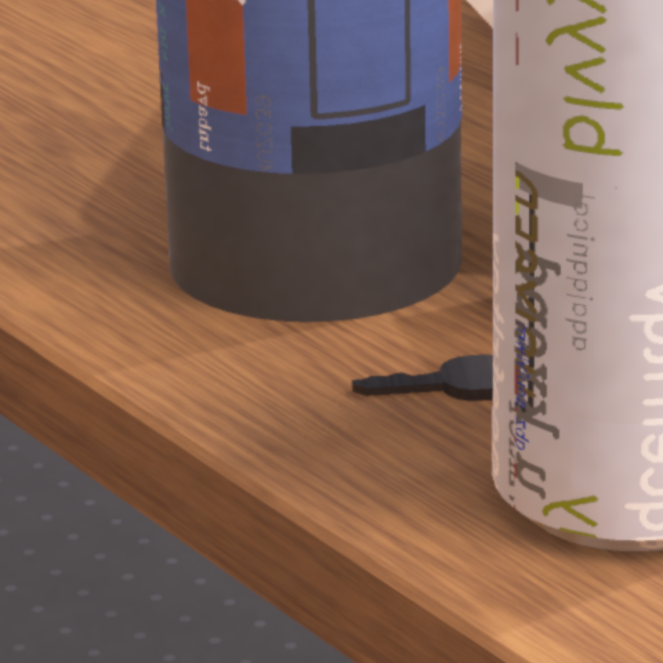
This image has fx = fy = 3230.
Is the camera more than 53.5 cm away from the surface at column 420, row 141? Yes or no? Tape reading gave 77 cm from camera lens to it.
Yes.
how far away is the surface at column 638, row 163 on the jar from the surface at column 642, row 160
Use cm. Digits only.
0.1
